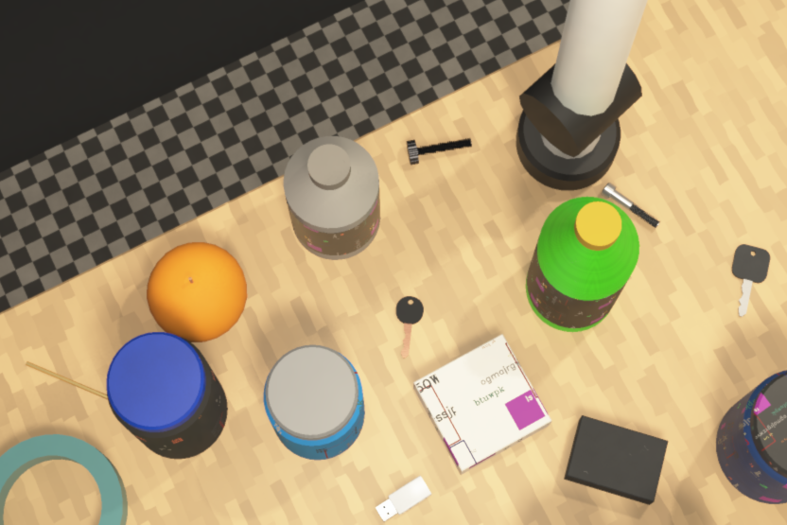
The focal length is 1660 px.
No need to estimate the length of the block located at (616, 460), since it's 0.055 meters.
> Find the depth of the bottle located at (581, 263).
roughly 0.938 meters
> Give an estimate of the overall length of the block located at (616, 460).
0.055 meters
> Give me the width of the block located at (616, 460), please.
roughly 0.039 meters
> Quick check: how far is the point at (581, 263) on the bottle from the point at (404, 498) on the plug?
roughly 0.198 meters
